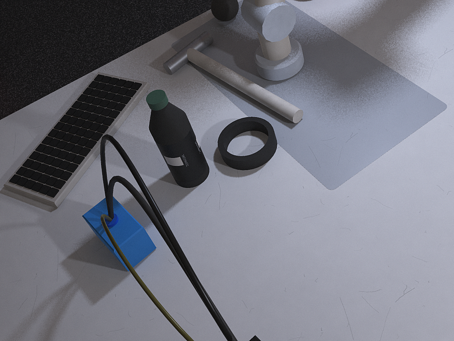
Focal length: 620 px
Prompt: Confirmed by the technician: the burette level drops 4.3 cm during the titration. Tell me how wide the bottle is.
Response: 5.9 cm.

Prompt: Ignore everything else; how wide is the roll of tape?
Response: 9.4 cm.

